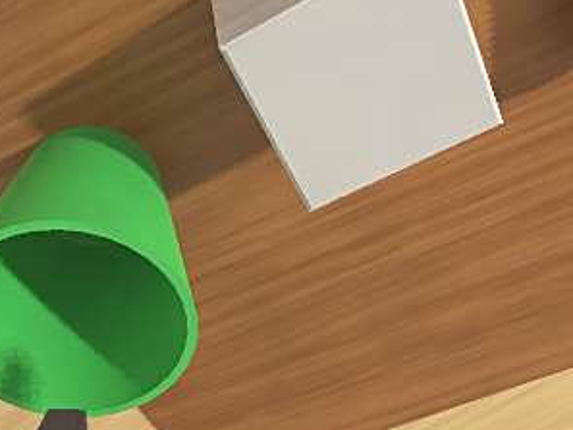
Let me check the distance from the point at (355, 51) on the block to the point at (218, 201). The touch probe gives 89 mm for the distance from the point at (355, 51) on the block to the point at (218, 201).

89 mm

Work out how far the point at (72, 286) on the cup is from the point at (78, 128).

51 mm

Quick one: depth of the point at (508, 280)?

270 mm

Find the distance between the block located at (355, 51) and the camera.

160 mm

